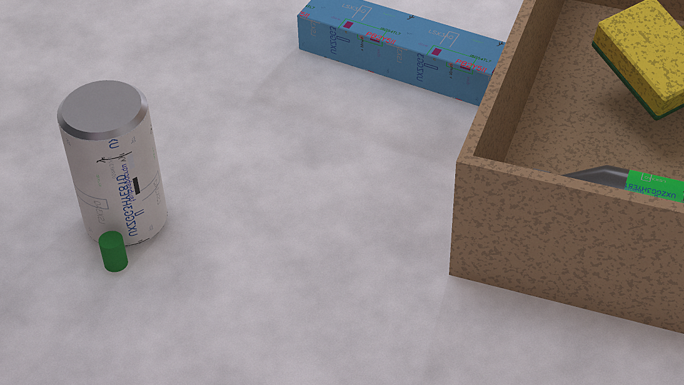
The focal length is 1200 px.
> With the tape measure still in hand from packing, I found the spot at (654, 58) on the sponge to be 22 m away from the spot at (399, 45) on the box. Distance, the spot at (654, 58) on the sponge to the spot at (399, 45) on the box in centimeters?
That 22 m doesn't fit this picture. I'd estimate 22 centimetres.
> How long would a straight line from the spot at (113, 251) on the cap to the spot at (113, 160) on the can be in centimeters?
7.7 centimetres
